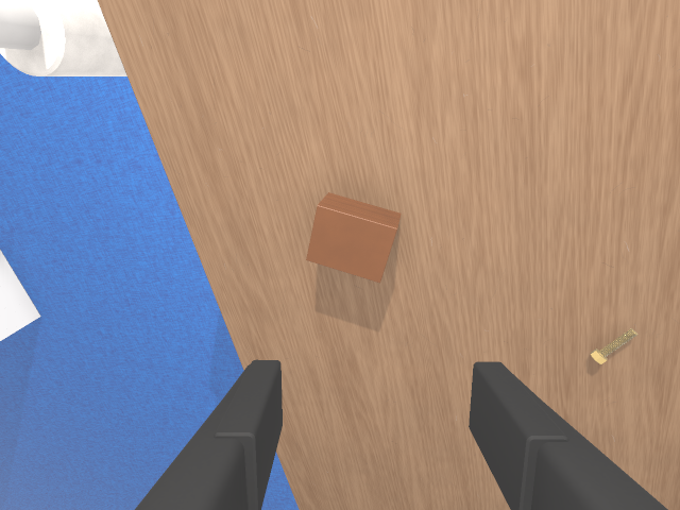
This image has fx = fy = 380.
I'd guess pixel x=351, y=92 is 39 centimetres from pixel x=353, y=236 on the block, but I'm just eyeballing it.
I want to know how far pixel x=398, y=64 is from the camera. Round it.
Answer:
32 centimetres
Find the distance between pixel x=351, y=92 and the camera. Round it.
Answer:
33 centimetres
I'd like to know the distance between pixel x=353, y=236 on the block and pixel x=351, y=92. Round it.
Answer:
13 centimetres
